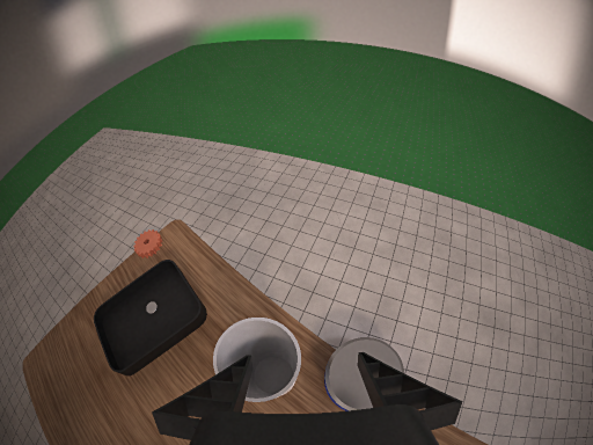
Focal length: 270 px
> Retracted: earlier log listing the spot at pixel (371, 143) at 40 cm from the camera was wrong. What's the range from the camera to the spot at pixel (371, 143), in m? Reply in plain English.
1.634 meters or so.
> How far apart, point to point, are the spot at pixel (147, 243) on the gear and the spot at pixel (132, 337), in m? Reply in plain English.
Around 0.159 meters, point to point.
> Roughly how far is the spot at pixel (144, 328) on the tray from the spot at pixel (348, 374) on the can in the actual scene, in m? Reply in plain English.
Looks like 0.274 meters.
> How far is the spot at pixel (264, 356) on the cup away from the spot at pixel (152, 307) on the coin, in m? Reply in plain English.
0.178 meters or so.
